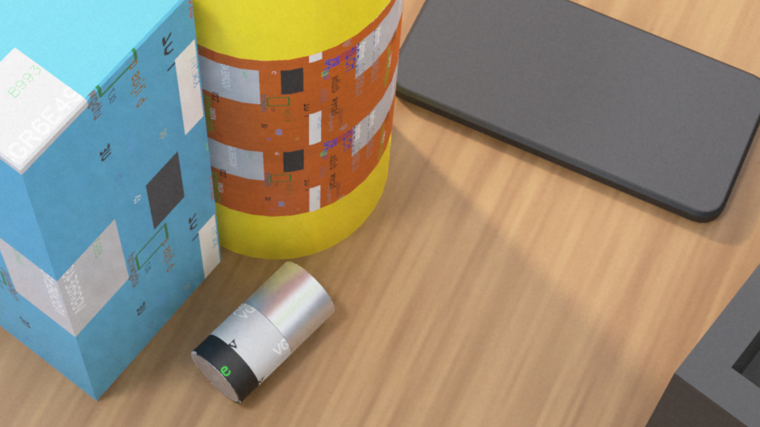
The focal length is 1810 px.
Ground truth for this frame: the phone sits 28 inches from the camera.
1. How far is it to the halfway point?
Going by the figure you gave, it's 14 inches.
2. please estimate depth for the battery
The distance from the camera to the battery is 25.5 inches.
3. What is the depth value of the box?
The distance from the camera to the box is 19.5 inches.
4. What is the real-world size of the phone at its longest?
The span of the phone along its longest direction is 5.5 inches.
